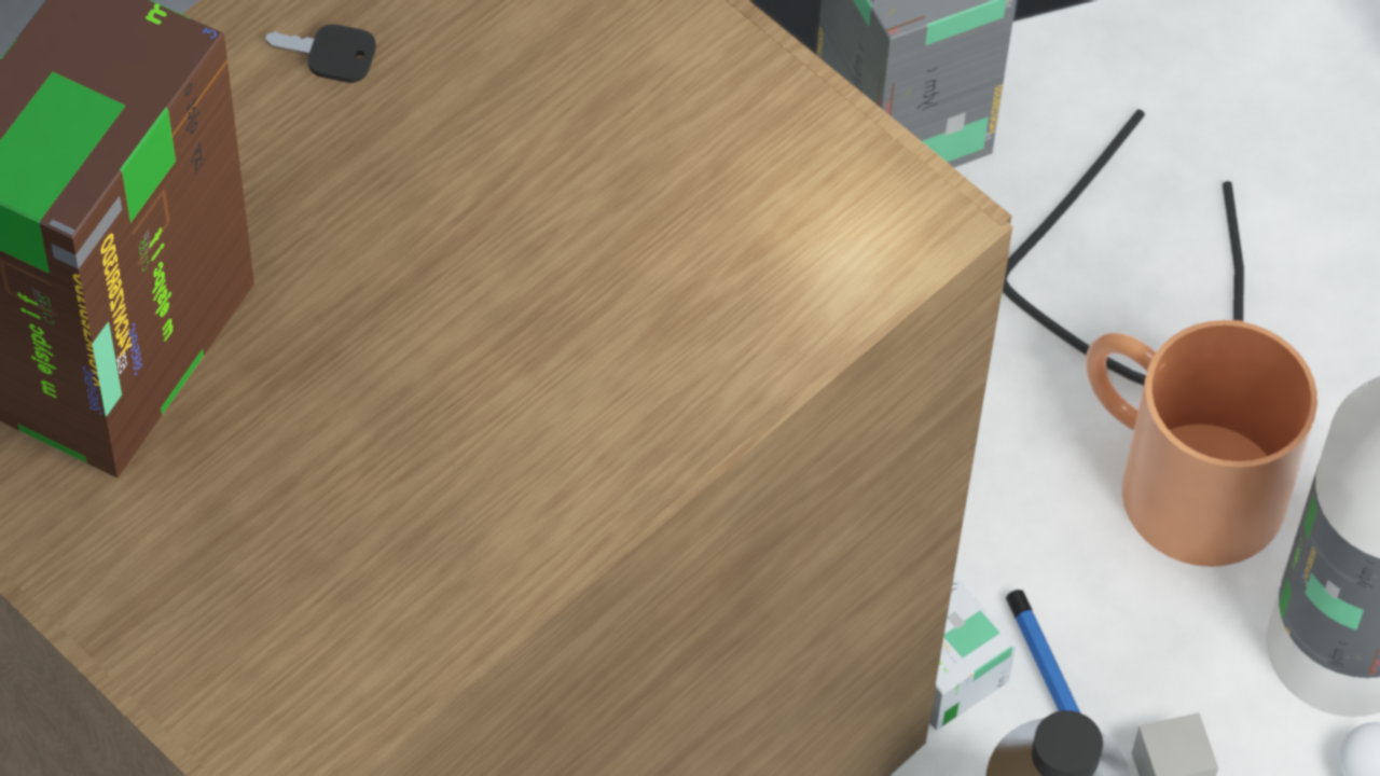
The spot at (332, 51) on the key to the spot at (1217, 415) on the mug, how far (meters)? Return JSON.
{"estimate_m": 0.6}
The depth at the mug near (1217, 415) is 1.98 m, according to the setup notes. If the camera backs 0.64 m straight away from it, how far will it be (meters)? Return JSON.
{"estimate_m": 2.62}
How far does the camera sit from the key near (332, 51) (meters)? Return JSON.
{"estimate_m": 1.56}
